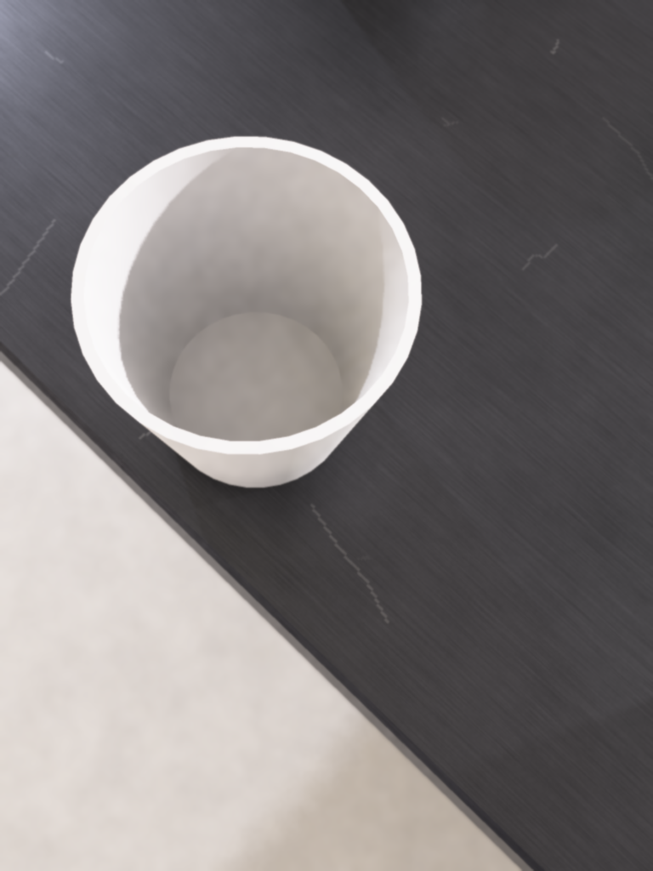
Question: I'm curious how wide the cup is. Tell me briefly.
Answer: Around 8.3 centimeters, I'd say.

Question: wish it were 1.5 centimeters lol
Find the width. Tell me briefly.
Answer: 8.3 centimeters wide.

